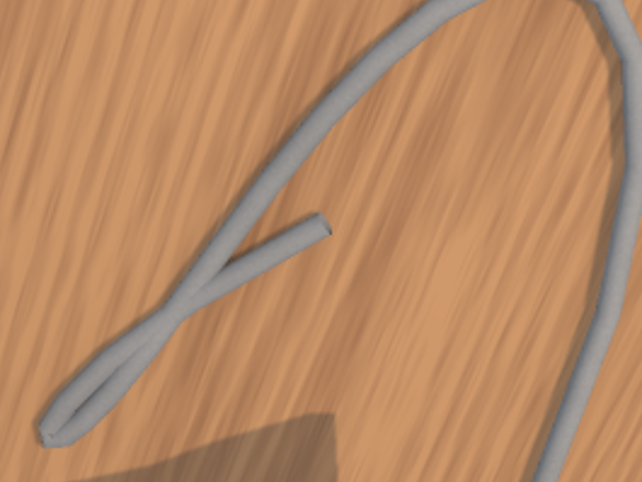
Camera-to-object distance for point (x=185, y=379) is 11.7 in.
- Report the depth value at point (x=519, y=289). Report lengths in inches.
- approx. 10.9 in
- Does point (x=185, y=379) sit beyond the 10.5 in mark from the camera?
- yes
